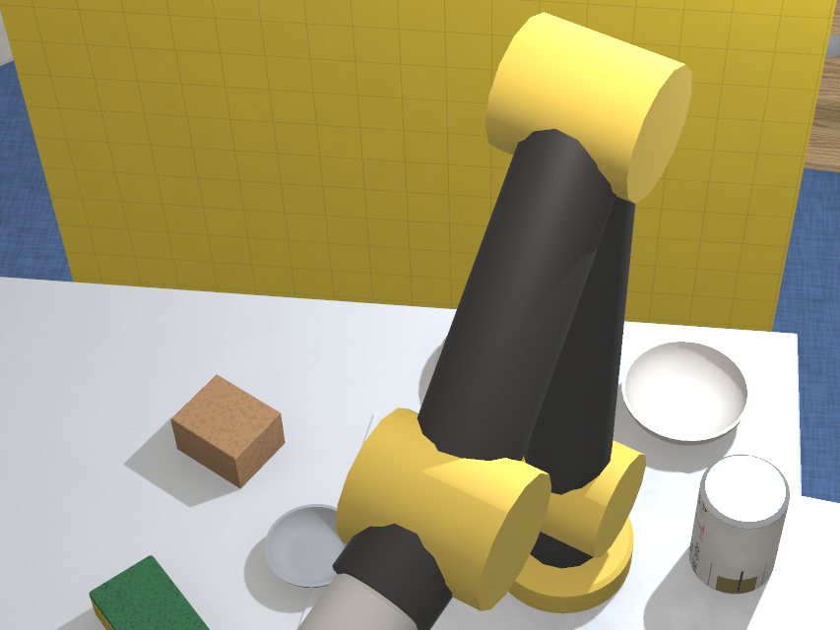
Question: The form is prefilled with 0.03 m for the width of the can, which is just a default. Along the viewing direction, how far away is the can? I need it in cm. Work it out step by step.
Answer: Physical size ~ 7.2 cm
Opposite edges: (696, 514), (781, 534)
Apparent size = sqrt((781 - 696)**2 + (534 - 514)**2) = 87 px
Focal length ~ 1760 px
Distance from the camera = focal length * physical size / apparent size = 1760 * 7.2 / 87 = 145.7 cm
